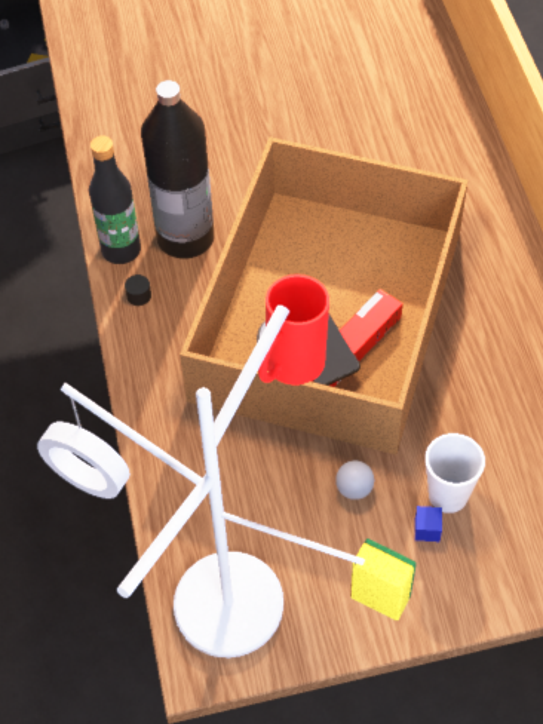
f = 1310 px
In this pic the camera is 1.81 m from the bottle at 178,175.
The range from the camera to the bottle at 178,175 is 1.81 m.
